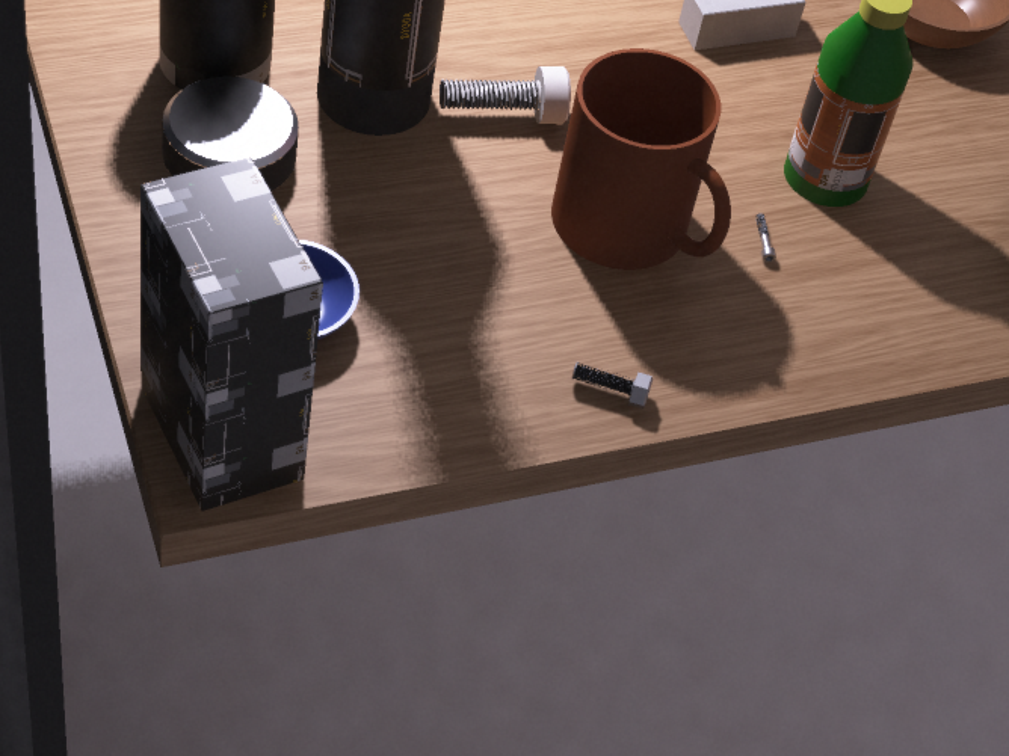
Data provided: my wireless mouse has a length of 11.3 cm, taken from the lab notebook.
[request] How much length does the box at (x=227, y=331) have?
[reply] 19.4 cm
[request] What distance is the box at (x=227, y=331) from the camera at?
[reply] 106 cm
